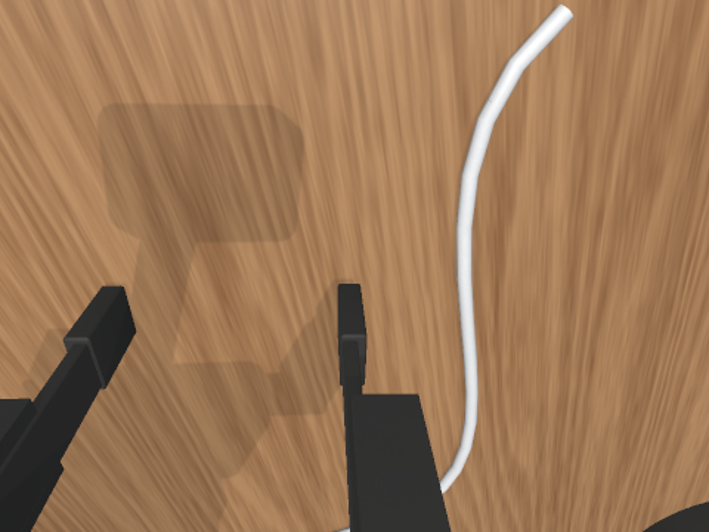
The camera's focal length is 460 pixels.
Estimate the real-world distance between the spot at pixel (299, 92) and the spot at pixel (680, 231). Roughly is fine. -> 12 cm
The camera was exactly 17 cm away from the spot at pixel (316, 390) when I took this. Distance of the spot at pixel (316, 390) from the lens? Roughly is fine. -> 17 cm
